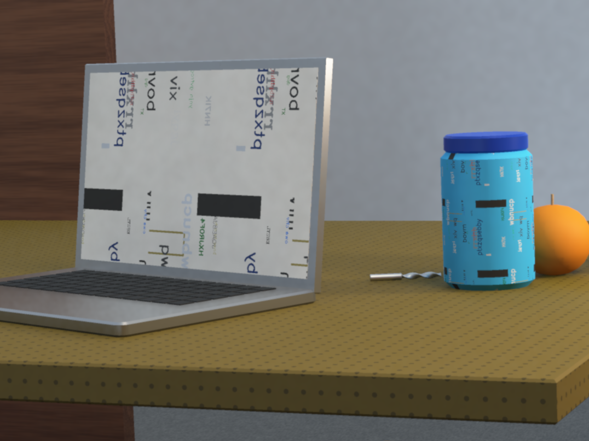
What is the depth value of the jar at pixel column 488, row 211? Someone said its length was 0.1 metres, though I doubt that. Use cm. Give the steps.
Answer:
Physical size ≈ 13.8 cm
Opposite edges: (485, 131), (489, 290)
Apparent size = sqrt((489 - 485)^2 + (290 - 131)^2) = 159 px
Focal length ≈ 1860 px
Distance from the camera = focal length * physical size / apparent size = 1860 * 13.8 / 159 = 161.4 cm
